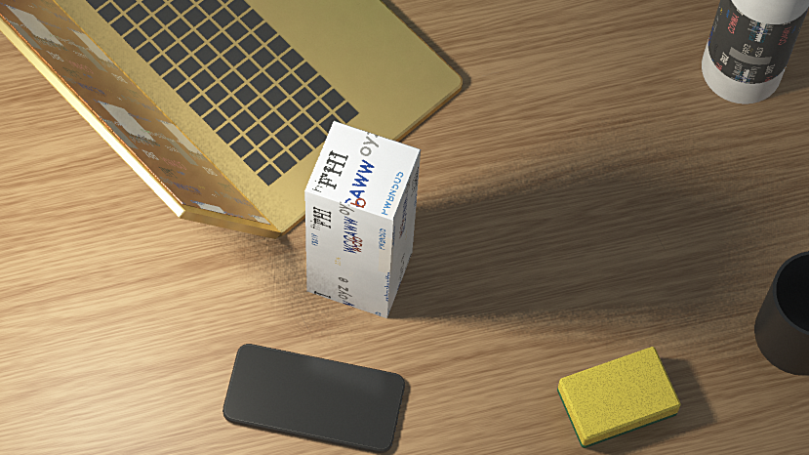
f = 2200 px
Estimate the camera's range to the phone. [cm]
190 cm.
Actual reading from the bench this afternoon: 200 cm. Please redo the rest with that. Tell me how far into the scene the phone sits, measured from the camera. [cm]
200 cm.
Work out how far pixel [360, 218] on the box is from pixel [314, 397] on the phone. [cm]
22 cm.
